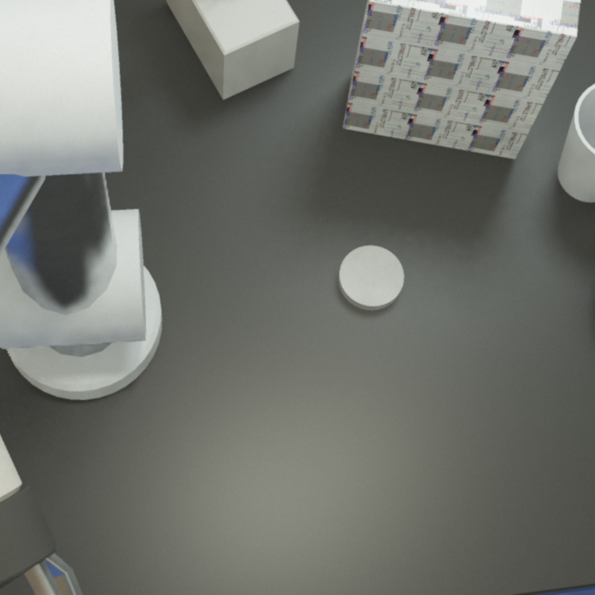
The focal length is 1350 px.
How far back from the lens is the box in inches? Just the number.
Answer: 42.1
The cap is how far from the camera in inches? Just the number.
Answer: 46.2
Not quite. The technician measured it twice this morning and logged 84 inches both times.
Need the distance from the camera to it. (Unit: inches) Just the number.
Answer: 84
